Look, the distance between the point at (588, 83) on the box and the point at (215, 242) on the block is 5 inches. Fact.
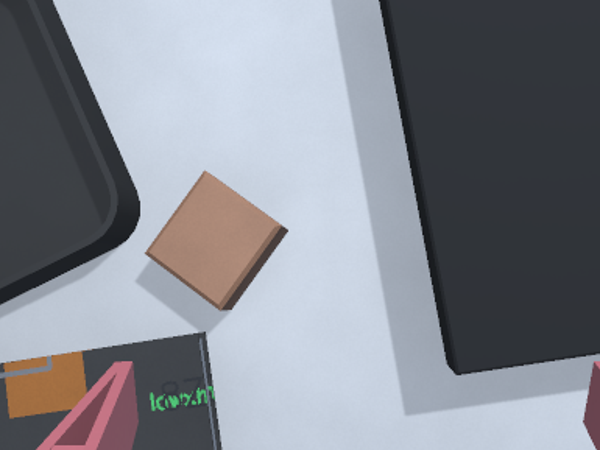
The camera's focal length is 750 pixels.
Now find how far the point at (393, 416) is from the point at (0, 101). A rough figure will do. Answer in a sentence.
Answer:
It comes to 7 inches.
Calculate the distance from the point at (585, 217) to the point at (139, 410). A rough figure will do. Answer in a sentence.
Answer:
I get 6 inches.
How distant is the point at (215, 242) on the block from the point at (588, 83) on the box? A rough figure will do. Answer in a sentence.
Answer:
I'll go with the given 5 inches.
